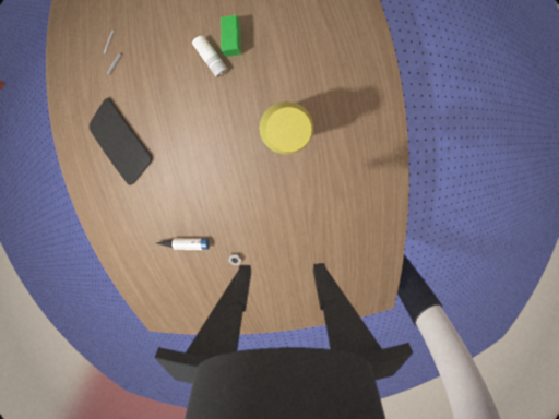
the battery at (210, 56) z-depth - 212 millimetres
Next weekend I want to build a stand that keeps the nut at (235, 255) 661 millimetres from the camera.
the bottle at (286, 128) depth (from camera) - 134 millimetres
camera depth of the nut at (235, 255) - 335 millimetres
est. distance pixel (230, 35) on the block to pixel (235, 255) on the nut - 316 millimetres
